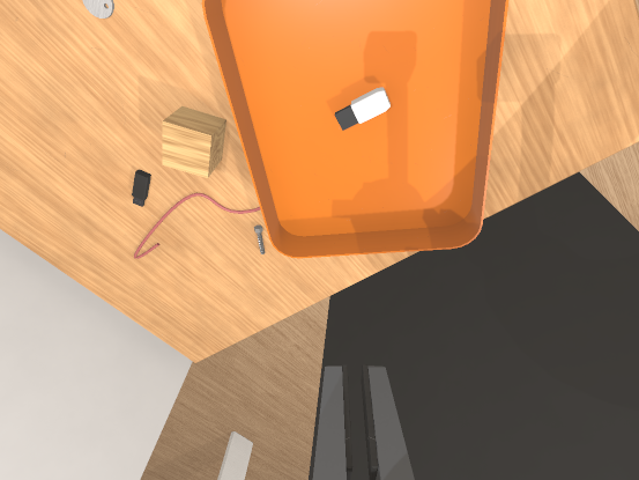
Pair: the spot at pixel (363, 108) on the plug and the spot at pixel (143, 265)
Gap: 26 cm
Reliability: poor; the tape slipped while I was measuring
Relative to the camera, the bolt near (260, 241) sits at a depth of 46.5 cm.
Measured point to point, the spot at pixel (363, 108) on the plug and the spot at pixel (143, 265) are 36.8 cm apart.
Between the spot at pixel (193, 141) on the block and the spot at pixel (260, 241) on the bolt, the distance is 15.1 cm.
